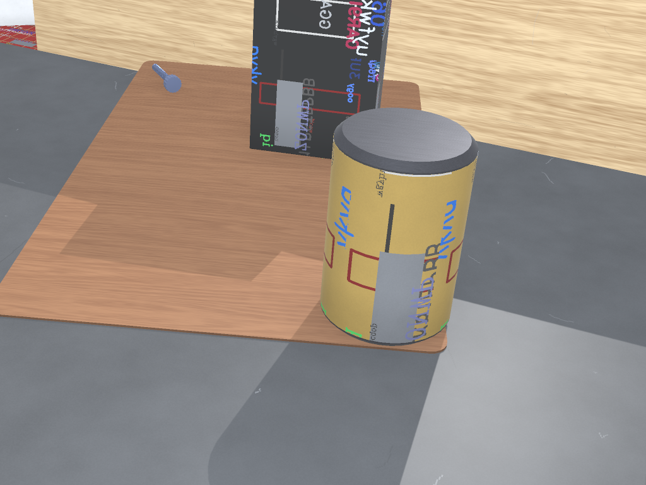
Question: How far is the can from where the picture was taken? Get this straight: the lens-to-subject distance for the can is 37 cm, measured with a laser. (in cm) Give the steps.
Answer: Depth ≈ 37.0 cm (as stated)
No estimate is needed, so the answer is 37.0 cm.
